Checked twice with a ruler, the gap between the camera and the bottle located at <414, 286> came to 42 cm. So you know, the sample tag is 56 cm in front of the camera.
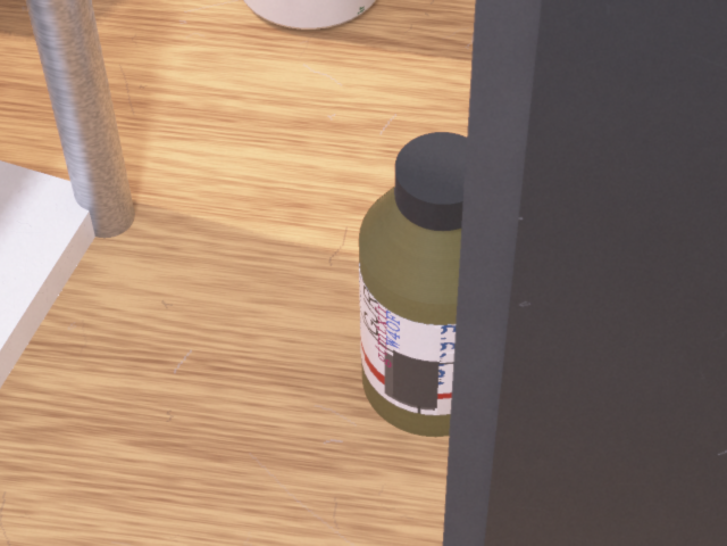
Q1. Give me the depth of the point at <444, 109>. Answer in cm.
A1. 55.9 centimeters

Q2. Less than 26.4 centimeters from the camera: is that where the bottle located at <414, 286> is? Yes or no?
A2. No

